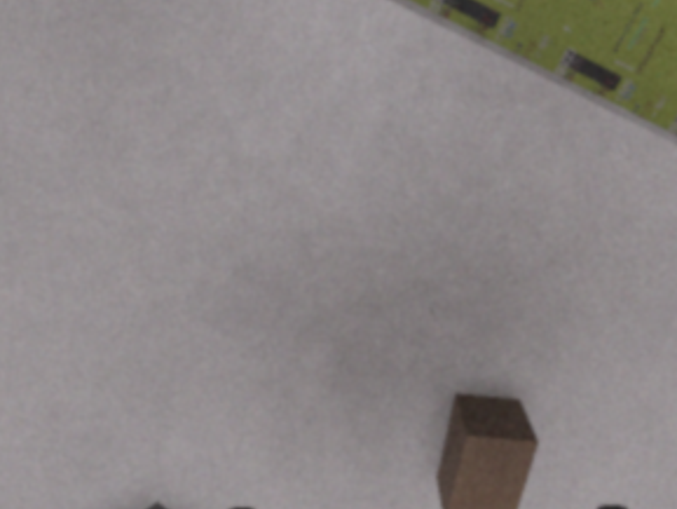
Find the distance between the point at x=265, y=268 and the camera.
The camera is separated from the point at x=265, y=268 by 16.5 cm.
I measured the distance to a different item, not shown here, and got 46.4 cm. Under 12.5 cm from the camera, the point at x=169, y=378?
No
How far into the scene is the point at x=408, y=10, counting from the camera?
The depth of the point at x=408, y=10 is 13.9 cm.
